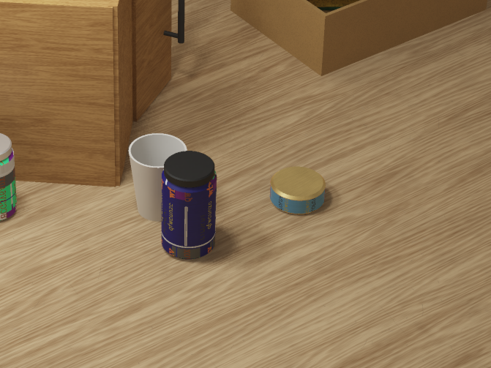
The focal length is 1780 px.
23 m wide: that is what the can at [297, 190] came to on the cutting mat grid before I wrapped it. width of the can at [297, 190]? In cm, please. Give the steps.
23 m can't be right, so I'll go by the picture.
Depth ~ 273.3 cm
Opposite edges: (270, 190), (325, 190)
Size in the image = 325 - 270 = 55 px
Real size = depth * size in the image / focal length = 273.3 * 55 / 1780 = 8.4 cm
